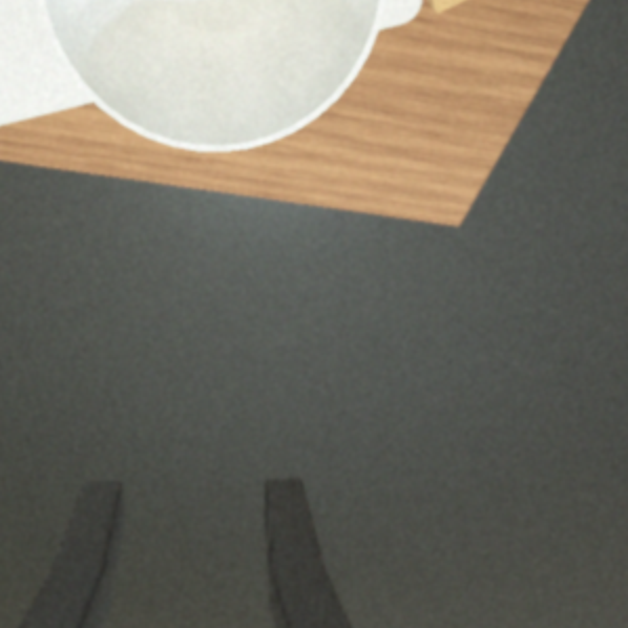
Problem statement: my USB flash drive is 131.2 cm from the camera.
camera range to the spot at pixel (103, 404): 190.7 cm.
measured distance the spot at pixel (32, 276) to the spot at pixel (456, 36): 133.9 cm.
